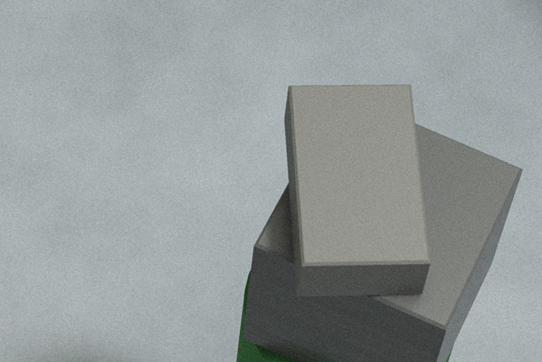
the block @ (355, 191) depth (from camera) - 15 inches
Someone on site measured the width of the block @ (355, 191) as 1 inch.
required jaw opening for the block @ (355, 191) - 1 inch
